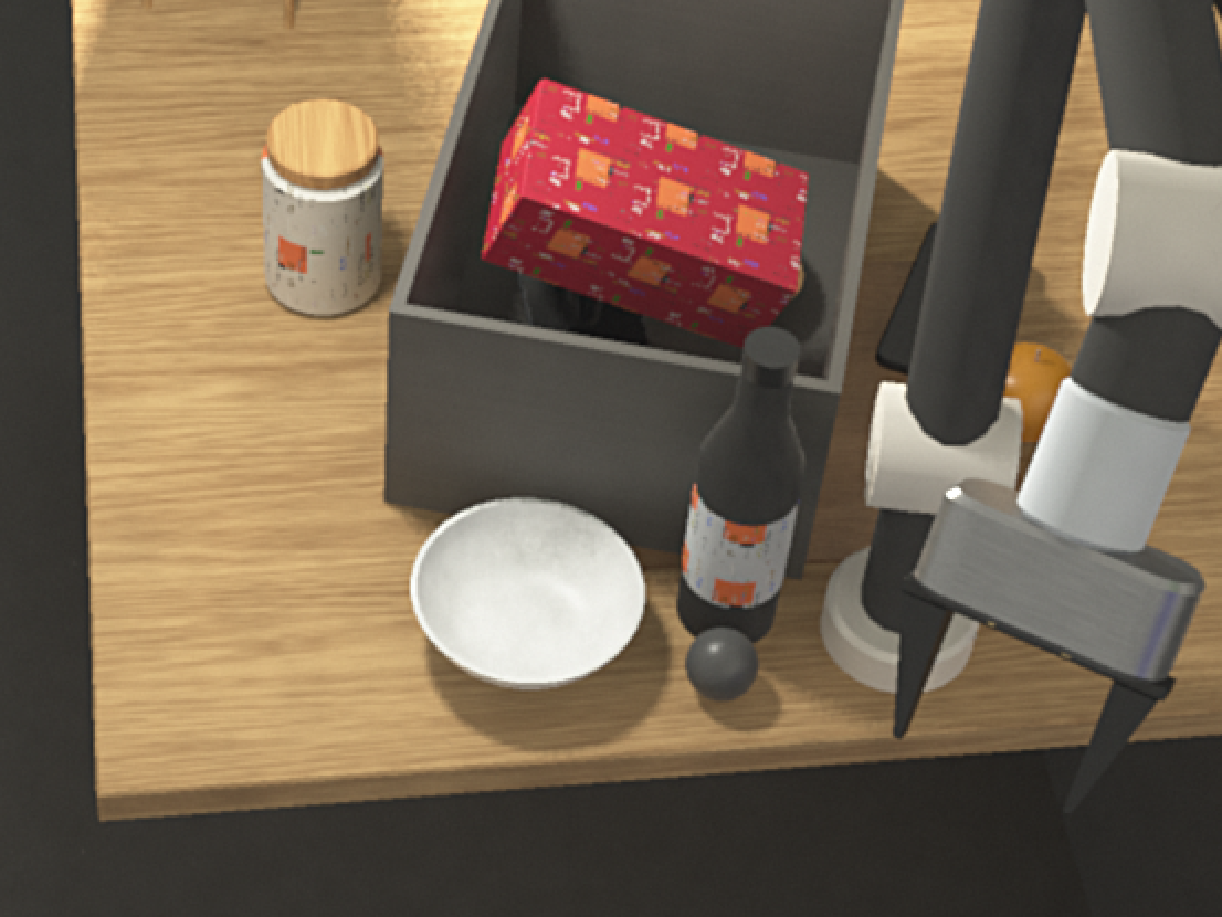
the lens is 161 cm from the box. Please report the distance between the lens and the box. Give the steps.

Depth ≈ 161.0 cm (as stated)
No estimate is needed, so the answer is 161.0 cm.
